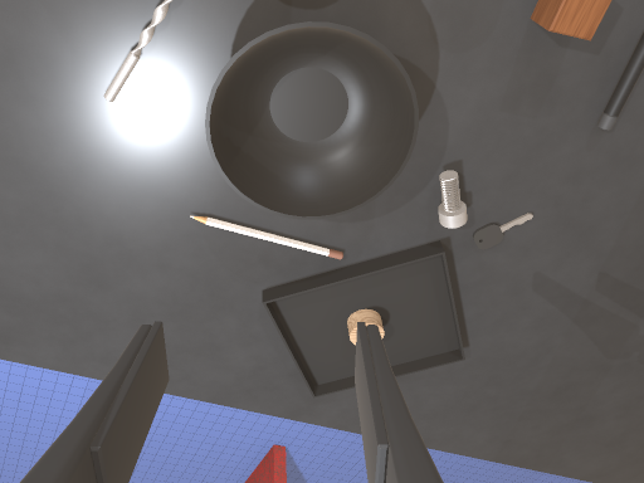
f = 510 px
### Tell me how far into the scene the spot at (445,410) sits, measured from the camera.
~0.684 metres

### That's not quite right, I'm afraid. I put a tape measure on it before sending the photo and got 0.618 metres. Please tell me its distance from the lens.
0.618 metres

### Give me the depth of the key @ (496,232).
~0.448 metres

